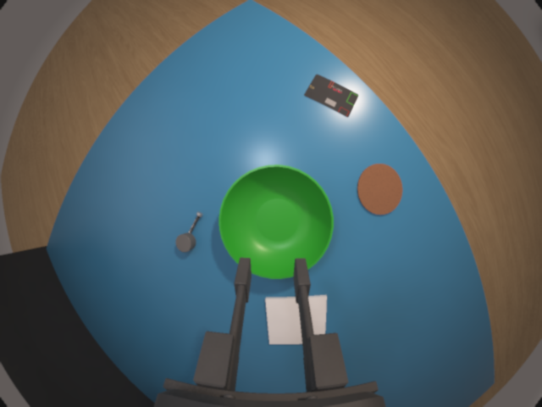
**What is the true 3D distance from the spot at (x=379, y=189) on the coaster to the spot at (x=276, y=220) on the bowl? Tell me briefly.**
They're about 17.9 cm apart.

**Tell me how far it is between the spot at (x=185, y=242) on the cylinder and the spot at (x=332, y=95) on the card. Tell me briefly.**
Approximately 35.9 cm.

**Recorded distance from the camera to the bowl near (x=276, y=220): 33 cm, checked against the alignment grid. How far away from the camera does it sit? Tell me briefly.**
The depth is 33 cm.

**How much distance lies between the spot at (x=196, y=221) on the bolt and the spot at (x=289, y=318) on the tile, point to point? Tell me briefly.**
I get 23.8 cm.

